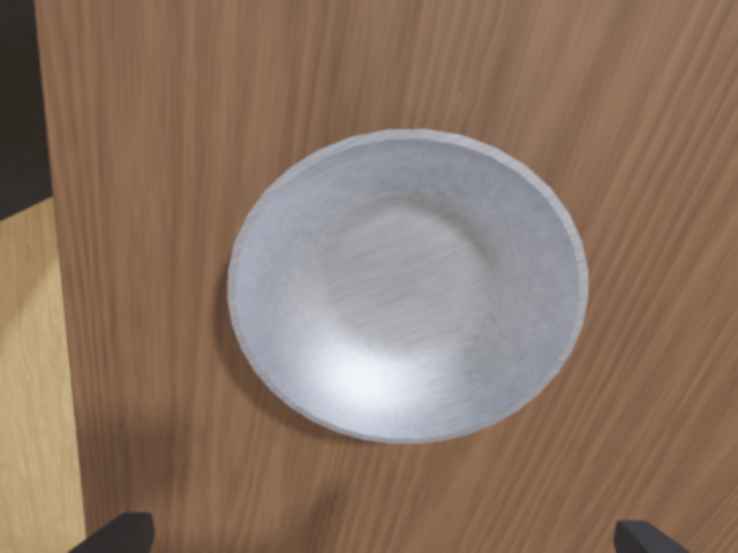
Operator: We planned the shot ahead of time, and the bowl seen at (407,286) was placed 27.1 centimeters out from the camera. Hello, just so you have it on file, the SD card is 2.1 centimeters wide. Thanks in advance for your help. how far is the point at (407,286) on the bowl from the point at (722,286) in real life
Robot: 17.2 centimeters
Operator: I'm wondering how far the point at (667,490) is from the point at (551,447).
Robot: 9.2 centimeters
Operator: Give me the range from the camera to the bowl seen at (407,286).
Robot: 27.1 centimeters
